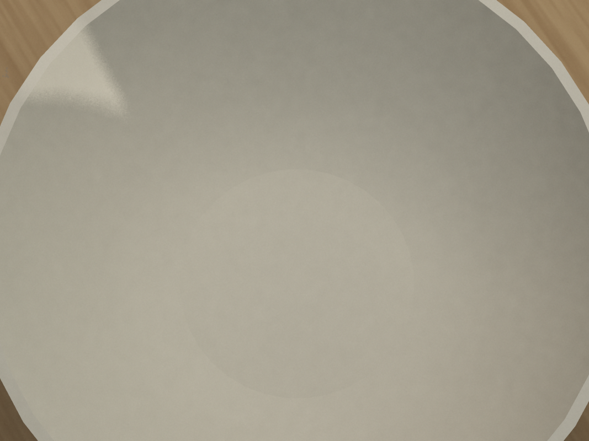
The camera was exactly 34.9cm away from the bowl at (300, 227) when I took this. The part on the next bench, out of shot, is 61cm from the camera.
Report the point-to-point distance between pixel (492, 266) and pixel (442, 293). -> Straight line: 1.3cm.
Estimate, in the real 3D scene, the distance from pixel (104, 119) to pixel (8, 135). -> It comes to 2.9cm.
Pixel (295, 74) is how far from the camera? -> 34.7cm.
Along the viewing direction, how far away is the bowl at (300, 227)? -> That's 34.9cm.
